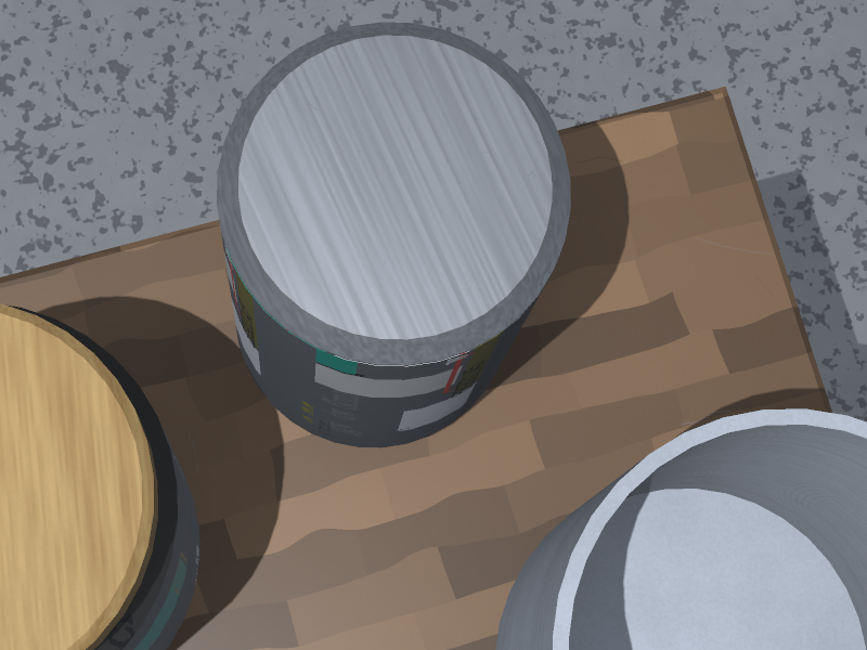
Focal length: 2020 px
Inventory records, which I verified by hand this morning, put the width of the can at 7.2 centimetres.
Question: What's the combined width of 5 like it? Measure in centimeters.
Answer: 36 centimetres

